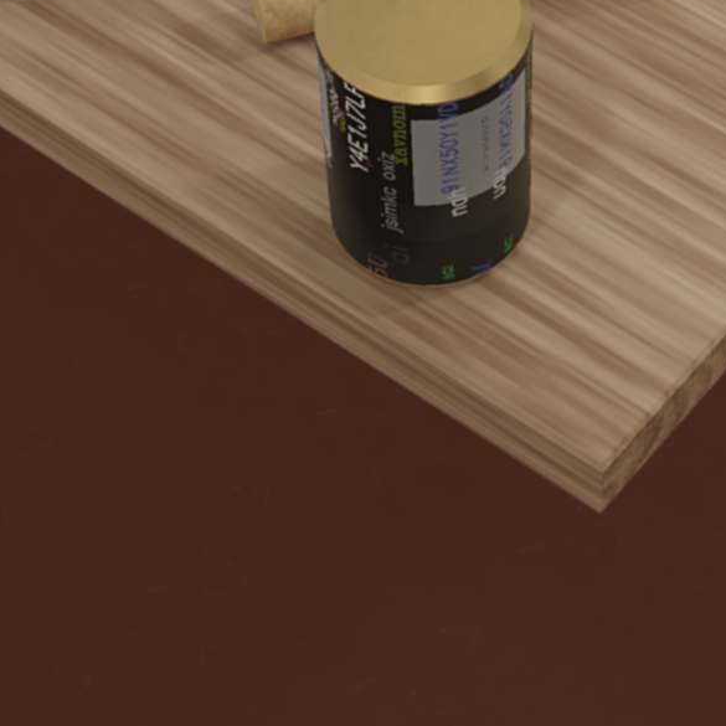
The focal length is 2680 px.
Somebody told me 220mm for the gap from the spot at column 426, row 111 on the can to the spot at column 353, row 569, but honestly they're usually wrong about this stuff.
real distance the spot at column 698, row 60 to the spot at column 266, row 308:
1049mm
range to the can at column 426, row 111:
887mm
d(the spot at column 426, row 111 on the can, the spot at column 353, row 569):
1058mm
